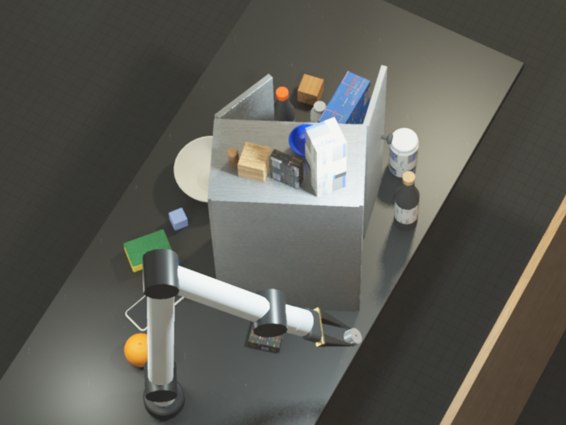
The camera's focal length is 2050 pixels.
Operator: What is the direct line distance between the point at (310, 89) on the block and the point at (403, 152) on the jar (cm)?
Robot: The distance is about 34 centimetres.
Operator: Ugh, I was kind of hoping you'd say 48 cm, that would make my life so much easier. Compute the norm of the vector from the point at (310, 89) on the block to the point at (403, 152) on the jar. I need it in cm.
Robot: approx 34 centimetres
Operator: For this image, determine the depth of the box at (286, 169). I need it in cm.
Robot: Approximately 452 centimetres.
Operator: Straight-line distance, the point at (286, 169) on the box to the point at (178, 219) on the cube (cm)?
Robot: About 68 centimetres.
